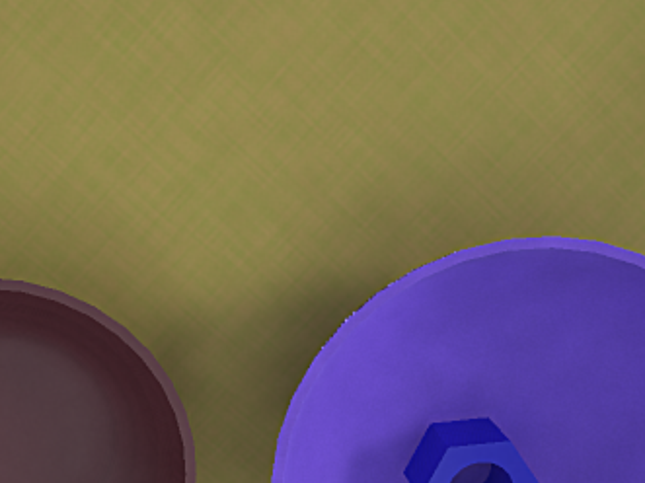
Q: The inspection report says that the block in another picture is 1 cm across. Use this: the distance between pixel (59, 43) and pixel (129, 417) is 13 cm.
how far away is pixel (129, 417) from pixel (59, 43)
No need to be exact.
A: 13 cm
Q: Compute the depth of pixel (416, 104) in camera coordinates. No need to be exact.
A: 29 cm
